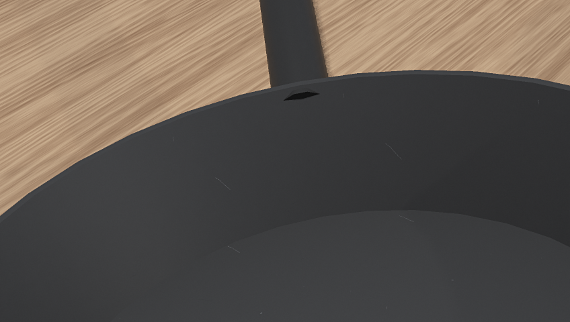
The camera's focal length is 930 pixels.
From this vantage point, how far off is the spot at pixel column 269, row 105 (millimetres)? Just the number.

330

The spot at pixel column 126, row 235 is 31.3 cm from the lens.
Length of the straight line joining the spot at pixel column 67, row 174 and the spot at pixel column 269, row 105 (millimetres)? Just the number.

74

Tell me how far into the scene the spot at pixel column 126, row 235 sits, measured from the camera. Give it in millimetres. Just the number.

313

